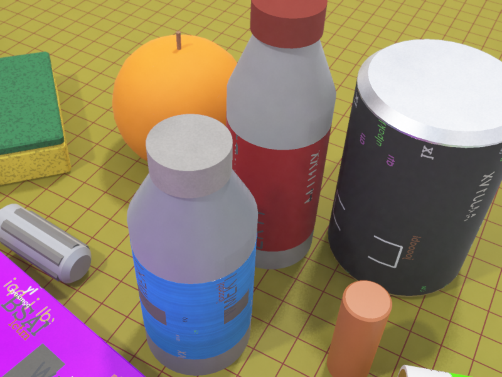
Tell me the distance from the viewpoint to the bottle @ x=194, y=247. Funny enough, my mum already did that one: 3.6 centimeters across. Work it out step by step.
True size = 3.6 cm (your figure)
Endpoints: (132, 254), (256, 234)
Size in pixels = √((256 − 132)² + (254 − 234)²) = 126 px
Focal length ≈ 610 px
Depth = focal length × true size ÷ size in pixels = 610 × 3.6 ÷ 126 = 17.4 cm
